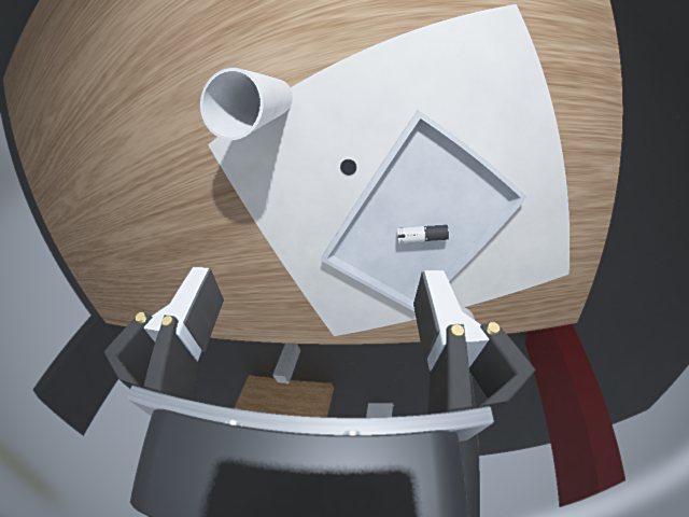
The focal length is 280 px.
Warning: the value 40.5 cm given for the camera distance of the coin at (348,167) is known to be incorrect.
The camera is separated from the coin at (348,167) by 34.9 cm.
